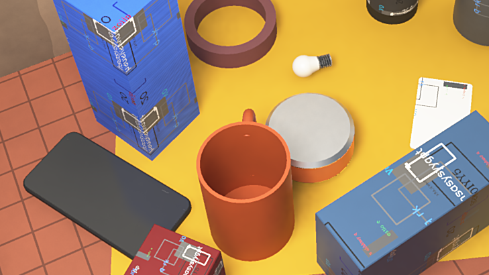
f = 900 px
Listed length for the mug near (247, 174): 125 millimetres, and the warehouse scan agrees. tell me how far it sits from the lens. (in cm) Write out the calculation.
Actual size = 12.5 cm (as stated)
Edge pixels: (234, 122), (264, 258)
Size in pixels = √((264 − 234)² + (258 − 122)²) = 139 px
Depth = focal length × actual size / size in pixels = 900 × 12.5 / 139 = 80.9 cm
